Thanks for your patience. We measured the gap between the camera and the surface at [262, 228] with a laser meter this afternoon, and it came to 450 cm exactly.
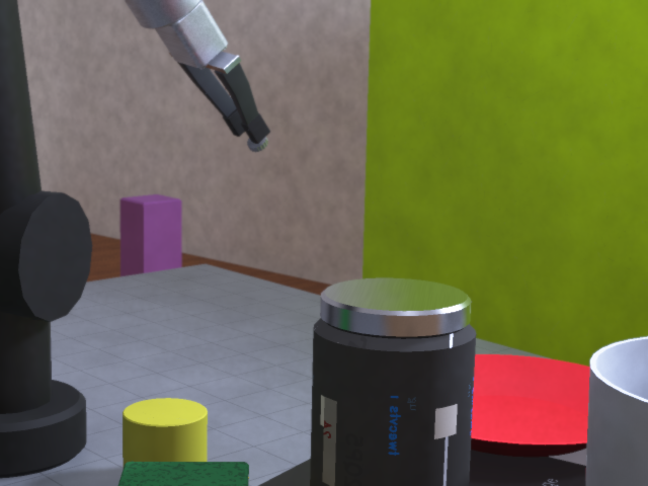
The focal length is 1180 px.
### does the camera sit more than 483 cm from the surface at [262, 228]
No

